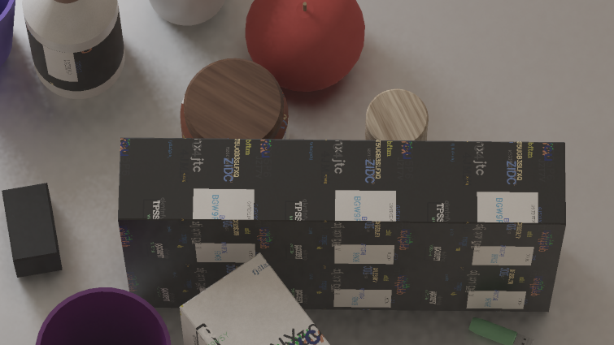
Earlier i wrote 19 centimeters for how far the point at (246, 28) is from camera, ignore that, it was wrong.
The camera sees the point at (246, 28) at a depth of 237 centimeters.
